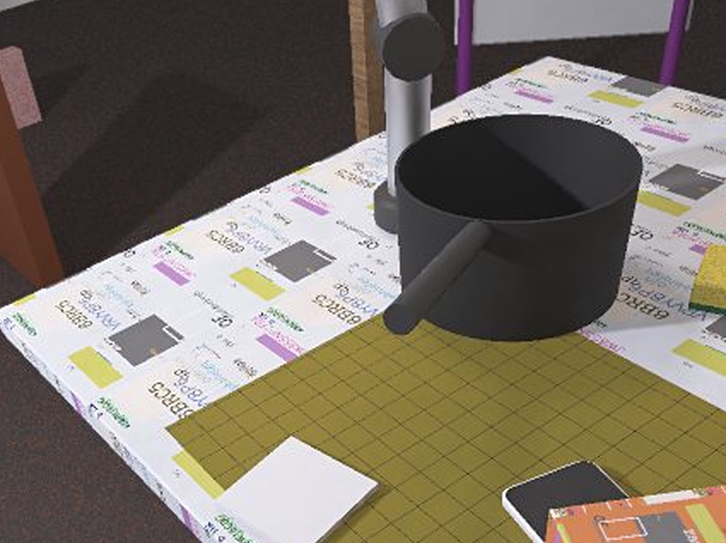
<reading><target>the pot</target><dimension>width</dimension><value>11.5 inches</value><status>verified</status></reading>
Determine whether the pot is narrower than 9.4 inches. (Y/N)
N.

